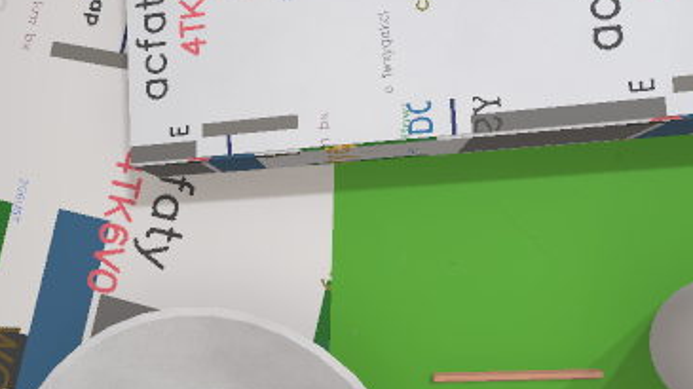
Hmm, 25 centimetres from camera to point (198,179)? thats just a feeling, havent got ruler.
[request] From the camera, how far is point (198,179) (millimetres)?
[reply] 178 mm
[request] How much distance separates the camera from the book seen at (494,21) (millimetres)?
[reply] 159 mm
